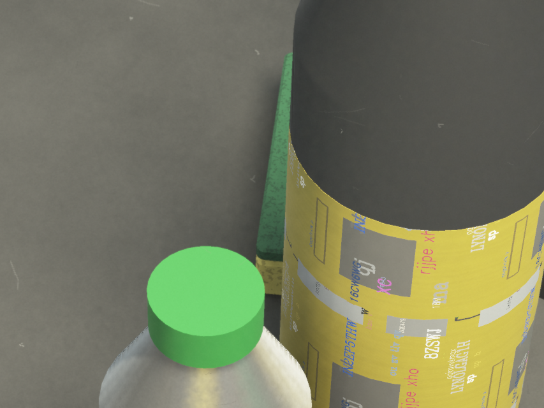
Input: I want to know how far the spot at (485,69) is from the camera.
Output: 0.542 meters or so.
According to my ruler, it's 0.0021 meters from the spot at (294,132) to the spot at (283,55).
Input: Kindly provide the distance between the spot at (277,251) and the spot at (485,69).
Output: About 0.207 meters apart.
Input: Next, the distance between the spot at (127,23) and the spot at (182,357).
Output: That's roughly 0.314 meters.
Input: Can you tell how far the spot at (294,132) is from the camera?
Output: It's about 0.589 meters away.
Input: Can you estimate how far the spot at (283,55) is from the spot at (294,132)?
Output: I think there's been a mix-up: it looks like 0.25 meters, not 0.0021 meters.
